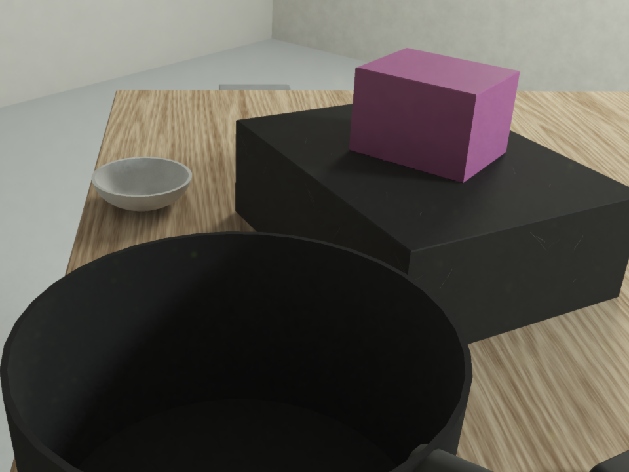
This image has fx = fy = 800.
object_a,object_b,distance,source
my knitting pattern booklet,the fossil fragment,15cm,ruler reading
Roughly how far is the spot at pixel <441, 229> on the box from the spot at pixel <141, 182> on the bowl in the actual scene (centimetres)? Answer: 34.1
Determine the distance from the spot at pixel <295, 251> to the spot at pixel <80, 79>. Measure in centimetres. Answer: 346.7
